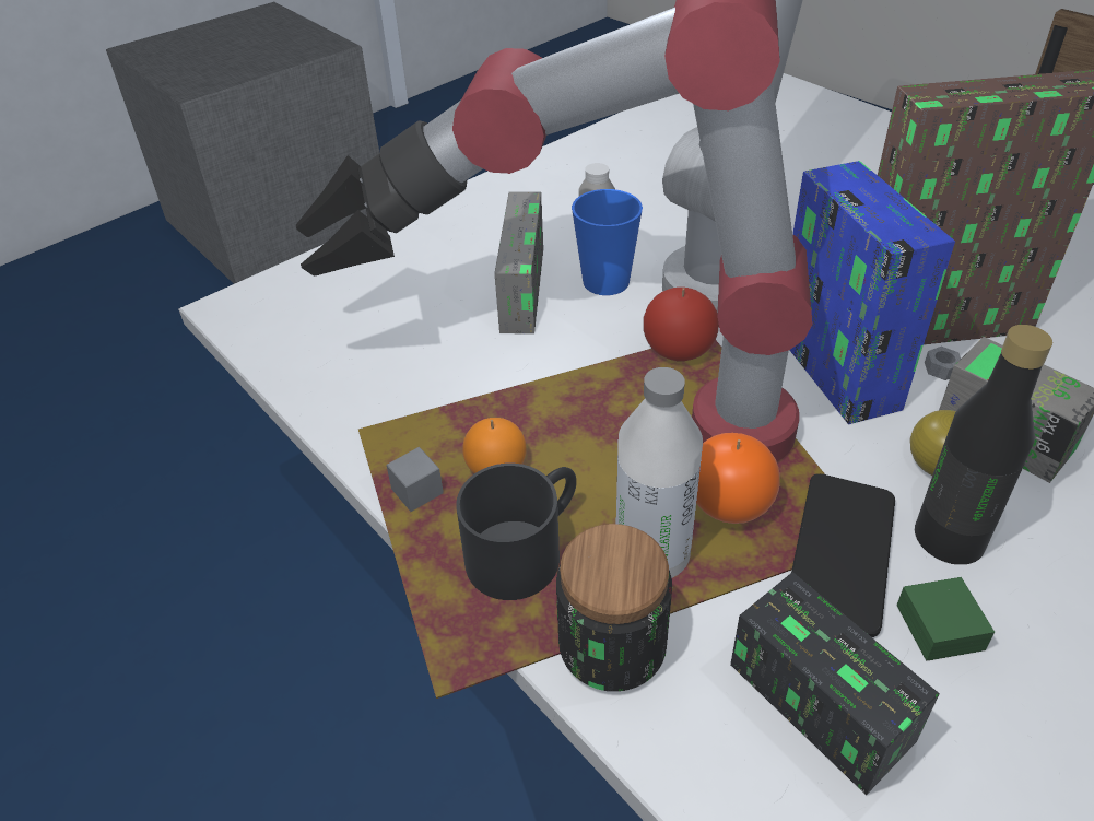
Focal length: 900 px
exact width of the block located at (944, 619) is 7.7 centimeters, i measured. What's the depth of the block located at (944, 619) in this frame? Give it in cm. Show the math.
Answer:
True size = 7.7 cm (your figure)
Edge pixels: (913, 634), (976, 601)
Size in the image = √((976 - 913)² + (634 - 601)²) = 71 px
Depth = focal length × true size / size in the image = 900 × 7.7 / 71 = 97.6 cm
